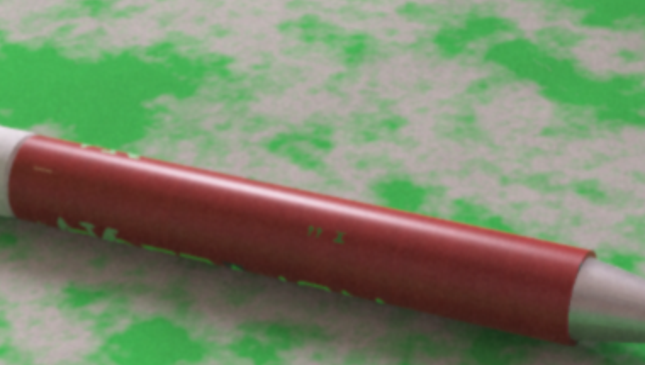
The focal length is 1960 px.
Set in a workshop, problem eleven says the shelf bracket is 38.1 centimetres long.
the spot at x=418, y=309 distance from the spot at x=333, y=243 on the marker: 1.5 centimetres
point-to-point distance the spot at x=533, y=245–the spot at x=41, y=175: 7.7 centimetres
